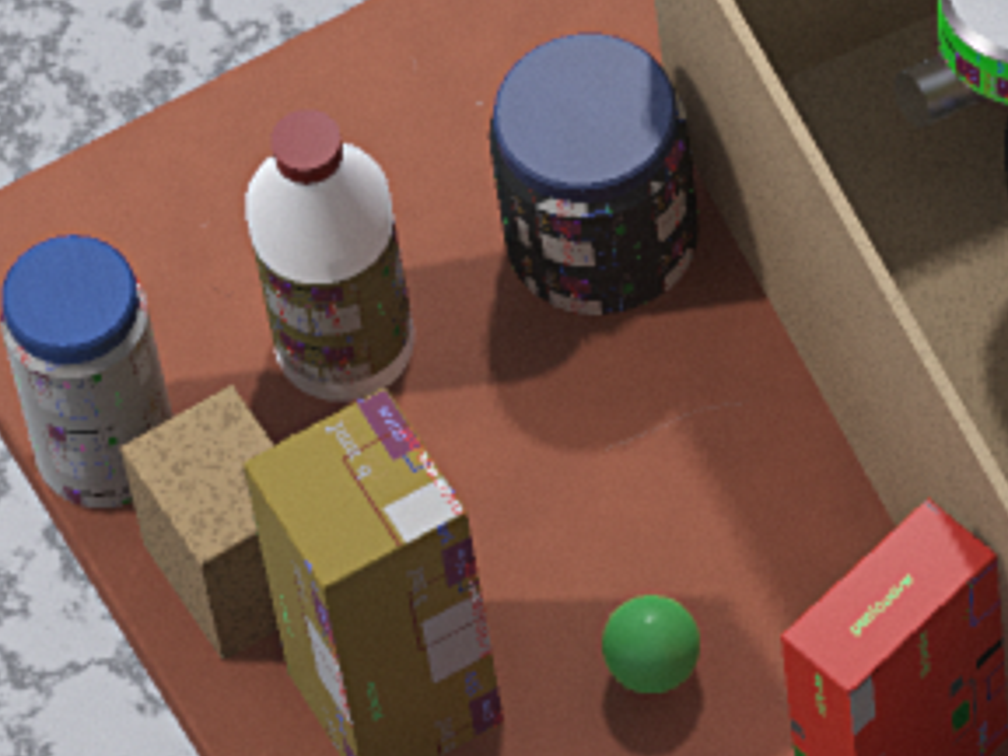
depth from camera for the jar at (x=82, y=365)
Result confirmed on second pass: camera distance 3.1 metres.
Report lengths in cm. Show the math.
Depth = 310.0 cm (from the question)
So the depth is 310.0 cm.
